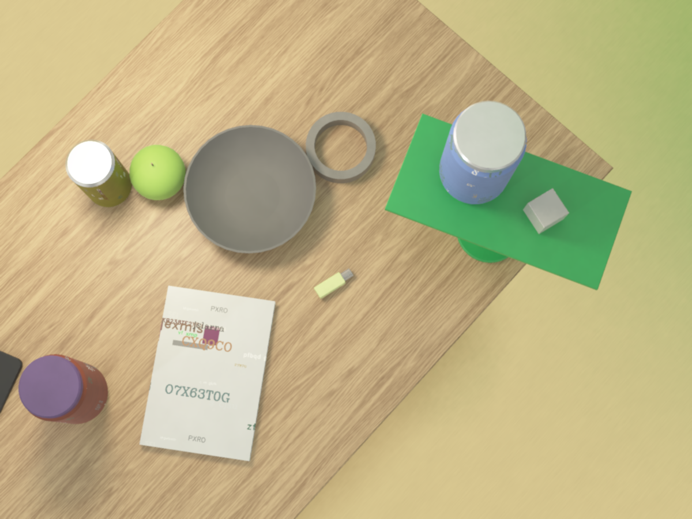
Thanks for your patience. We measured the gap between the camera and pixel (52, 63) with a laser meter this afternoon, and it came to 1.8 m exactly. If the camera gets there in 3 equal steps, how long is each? 0.6 m
